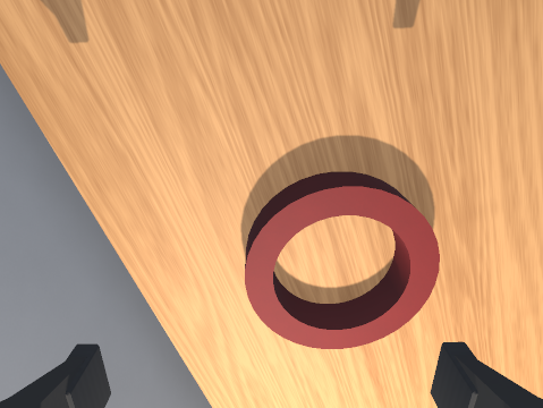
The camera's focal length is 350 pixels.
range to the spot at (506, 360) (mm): 257
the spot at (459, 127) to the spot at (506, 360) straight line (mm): 185
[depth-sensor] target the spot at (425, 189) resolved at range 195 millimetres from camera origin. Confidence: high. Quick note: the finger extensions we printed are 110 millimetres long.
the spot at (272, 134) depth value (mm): 180
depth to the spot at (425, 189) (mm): 195
